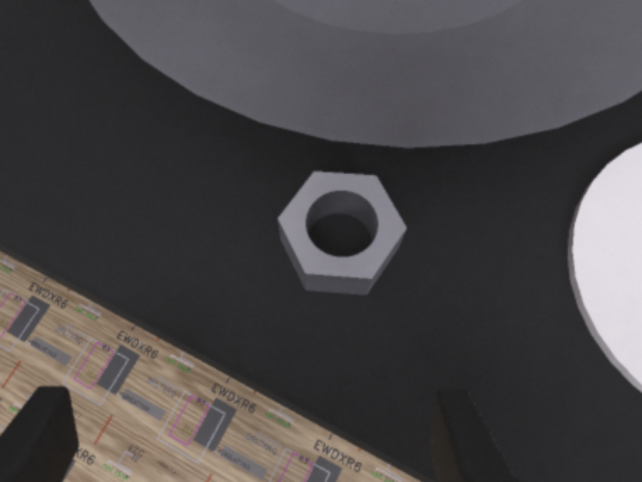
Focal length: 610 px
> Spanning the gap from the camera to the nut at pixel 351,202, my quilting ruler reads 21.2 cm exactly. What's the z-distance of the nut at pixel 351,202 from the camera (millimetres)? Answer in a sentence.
The stated value is 212 mm.
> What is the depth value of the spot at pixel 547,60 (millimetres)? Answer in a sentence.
The depth is 230 mm.
